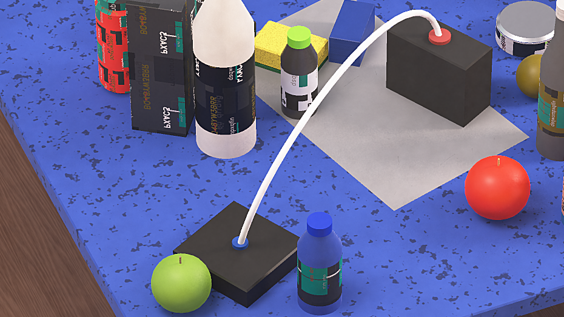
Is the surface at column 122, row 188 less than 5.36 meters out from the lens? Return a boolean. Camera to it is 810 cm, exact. False
